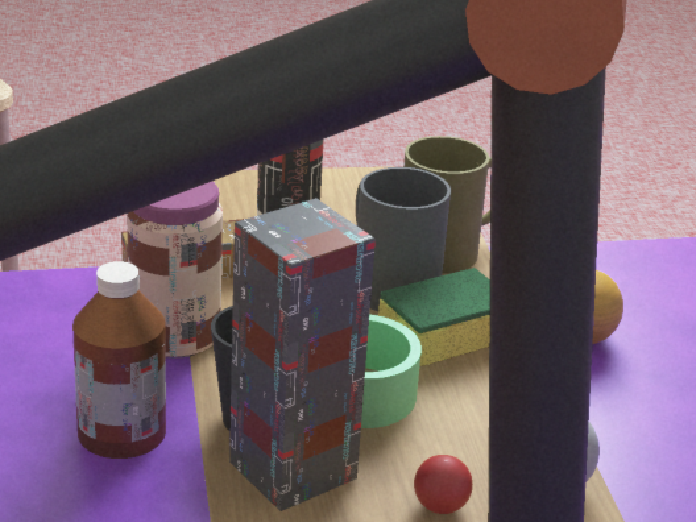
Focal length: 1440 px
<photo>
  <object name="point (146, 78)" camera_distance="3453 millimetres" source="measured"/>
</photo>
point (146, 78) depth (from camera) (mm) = 3453
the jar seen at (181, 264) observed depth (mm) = 1153
